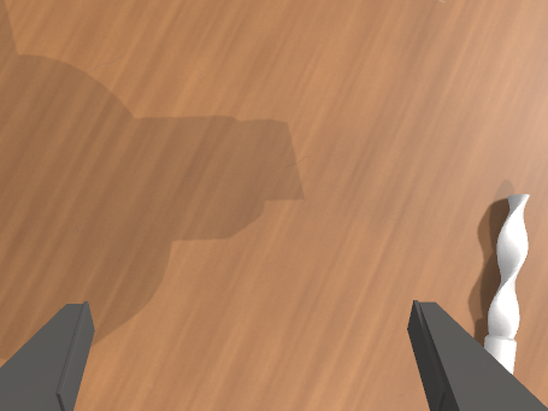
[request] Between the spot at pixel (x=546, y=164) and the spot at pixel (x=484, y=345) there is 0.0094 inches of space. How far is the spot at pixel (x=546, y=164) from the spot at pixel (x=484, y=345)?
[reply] It looks closer to 2.7 inches, so I'd double-check that 0.0094 inches.
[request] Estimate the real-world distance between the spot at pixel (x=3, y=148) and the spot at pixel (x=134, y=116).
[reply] ~1.8 inches
